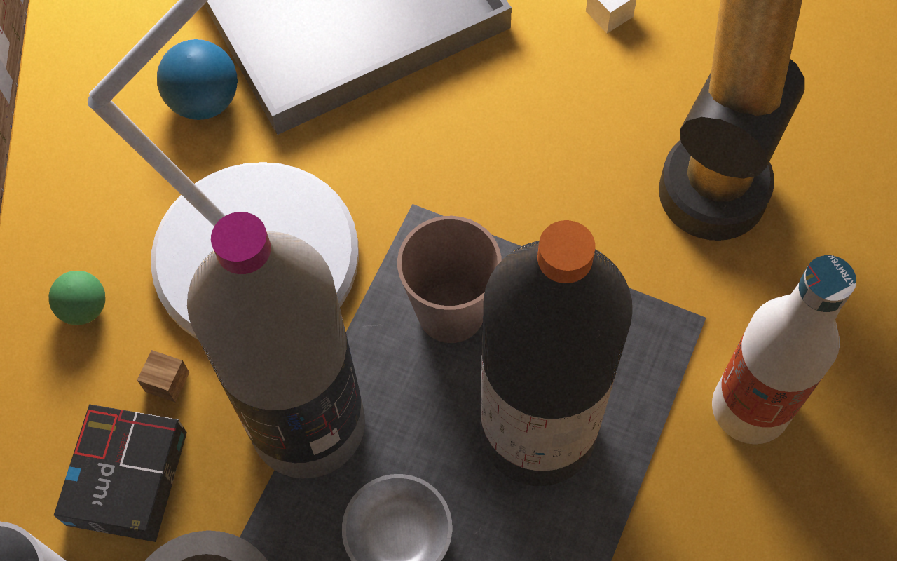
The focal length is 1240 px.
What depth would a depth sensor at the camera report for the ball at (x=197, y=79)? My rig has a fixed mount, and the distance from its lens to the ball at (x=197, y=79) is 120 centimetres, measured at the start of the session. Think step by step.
Depth ≈ 120.0 cm, as given
There's nothing to calculate: the depth is 120.0 cm.
